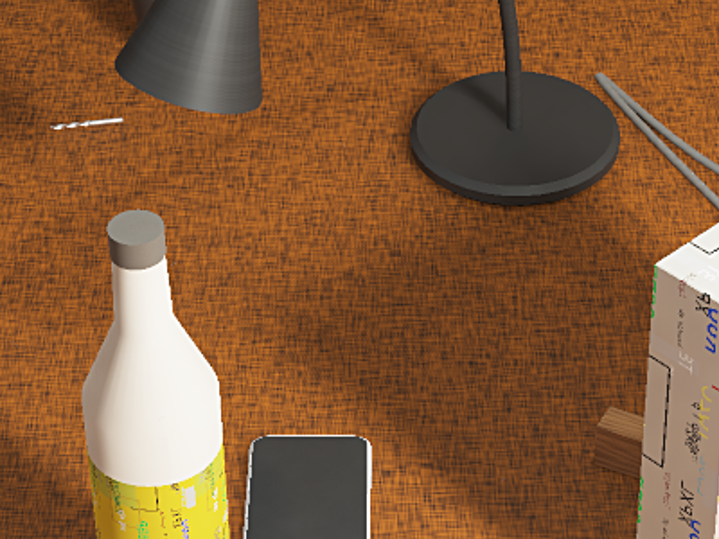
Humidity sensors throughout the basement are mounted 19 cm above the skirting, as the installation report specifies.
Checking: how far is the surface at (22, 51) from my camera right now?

203 cm

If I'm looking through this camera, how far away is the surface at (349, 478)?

164 cm

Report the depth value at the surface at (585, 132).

191 cm

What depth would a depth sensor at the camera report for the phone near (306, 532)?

161 cm

